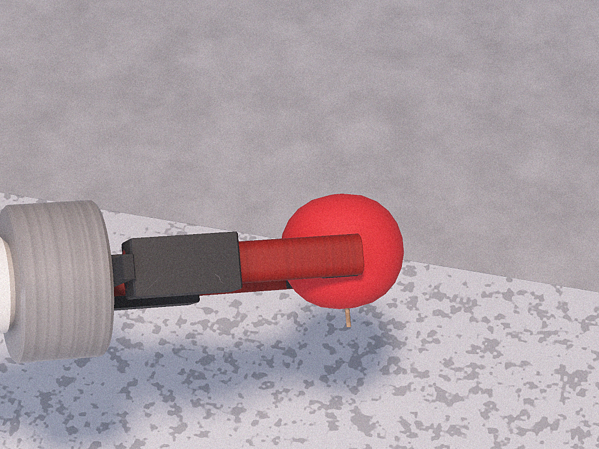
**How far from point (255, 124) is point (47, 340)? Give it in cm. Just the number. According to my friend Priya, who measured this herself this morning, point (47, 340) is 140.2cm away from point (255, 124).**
140.2

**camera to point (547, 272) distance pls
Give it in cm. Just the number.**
231.5

